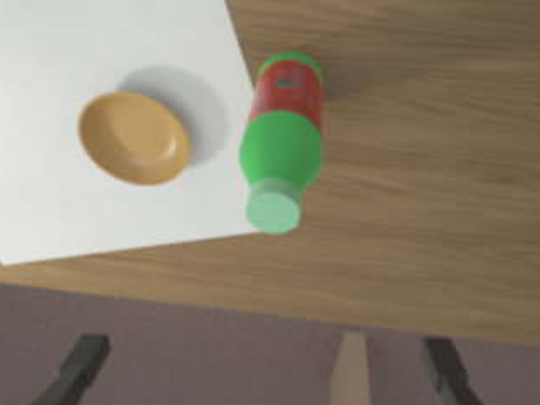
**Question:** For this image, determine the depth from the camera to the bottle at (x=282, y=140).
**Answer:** It's roughly 255 mm from the lens.

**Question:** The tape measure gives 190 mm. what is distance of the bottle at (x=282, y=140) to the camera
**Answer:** The answer is 190 mm.

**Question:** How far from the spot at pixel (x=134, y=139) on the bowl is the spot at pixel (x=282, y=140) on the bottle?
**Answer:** I get 156 mm.

